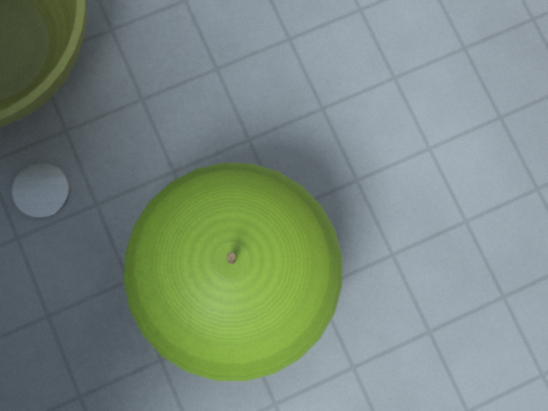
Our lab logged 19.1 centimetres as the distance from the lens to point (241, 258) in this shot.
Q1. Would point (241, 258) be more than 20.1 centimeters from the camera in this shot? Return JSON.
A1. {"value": false}

